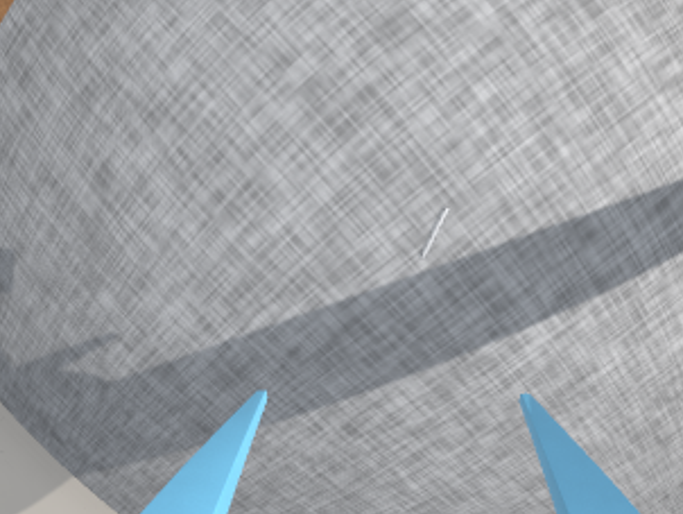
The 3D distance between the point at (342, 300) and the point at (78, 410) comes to 42 cm.
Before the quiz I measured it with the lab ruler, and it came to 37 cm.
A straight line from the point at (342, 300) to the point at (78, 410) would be 37 cm long.
